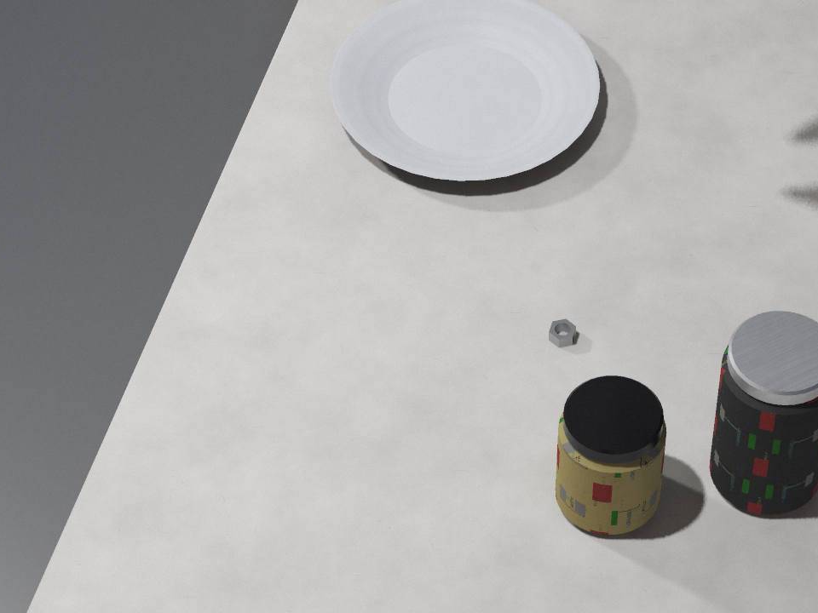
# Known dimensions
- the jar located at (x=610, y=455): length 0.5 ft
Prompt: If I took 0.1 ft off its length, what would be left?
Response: It works out to 0.4 ft.

